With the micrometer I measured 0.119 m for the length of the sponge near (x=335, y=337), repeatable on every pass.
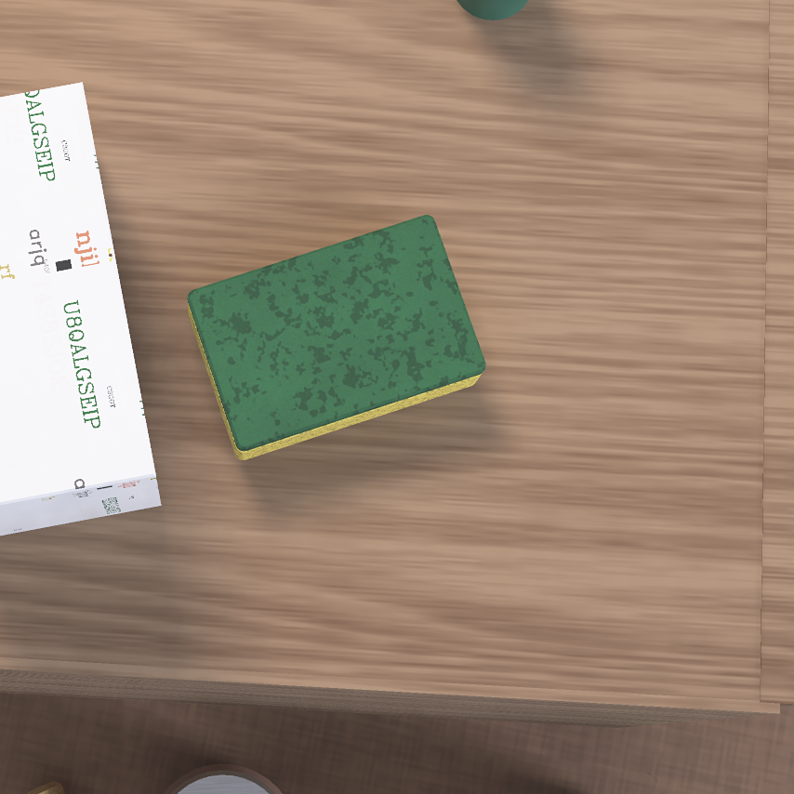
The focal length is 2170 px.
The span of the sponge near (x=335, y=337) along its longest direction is 0.119 m.
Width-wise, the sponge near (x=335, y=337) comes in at 0.08 m.
